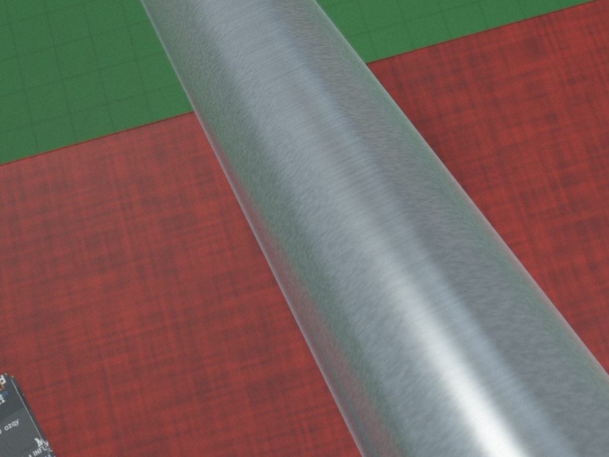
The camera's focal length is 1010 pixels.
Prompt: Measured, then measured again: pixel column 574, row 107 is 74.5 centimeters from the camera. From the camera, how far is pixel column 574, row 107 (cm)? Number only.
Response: 74.5

